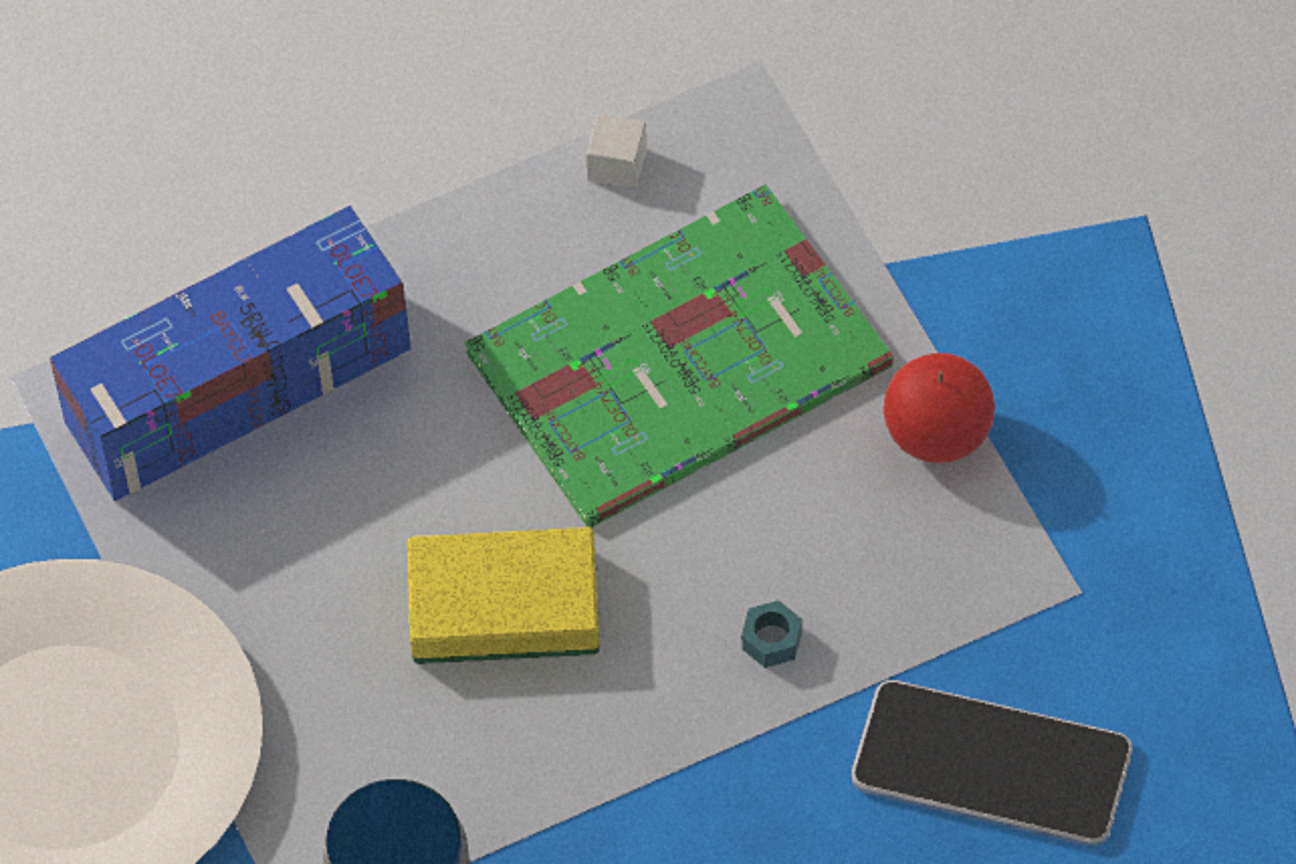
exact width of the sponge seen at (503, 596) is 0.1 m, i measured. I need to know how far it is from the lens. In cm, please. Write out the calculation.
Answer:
Physical size ≈ 10.0 cm, as given
Edge pixels: (499, 533), (506, 658)
Size in the image = √((506 − 499)² + (658 − 533)²) = 125 px
Focal length ≈ 5570 px
Distance from the camera = focal length × physical size ÷ size in the image = 5570 × 10.0 ÷ 125 = 445.6 cm
